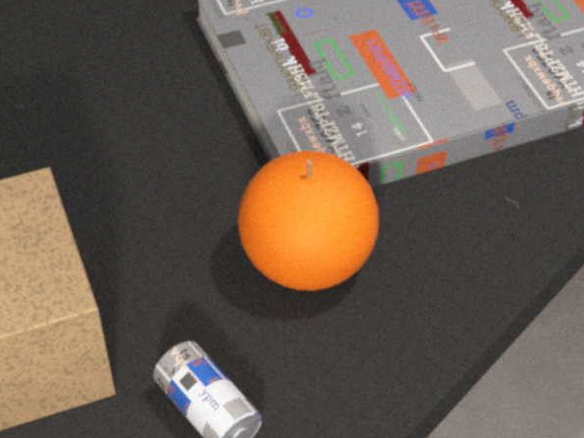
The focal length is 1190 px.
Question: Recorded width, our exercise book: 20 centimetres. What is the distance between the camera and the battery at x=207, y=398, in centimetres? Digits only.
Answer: 53.6

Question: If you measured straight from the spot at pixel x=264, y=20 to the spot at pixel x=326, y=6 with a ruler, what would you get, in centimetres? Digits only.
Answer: 3.9

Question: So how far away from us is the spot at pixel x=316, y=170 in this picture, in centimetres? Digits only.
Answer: 57.4

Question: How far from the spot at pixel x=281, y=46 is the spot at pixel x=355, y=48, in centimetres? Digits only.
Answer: 4.3

